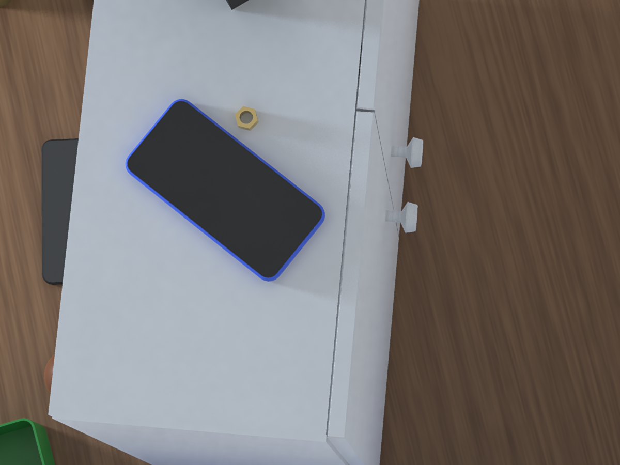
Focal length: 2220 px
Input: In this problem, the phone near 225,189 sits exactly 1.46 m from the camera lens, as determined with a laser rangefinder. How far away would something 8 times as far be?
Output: 11.68 m
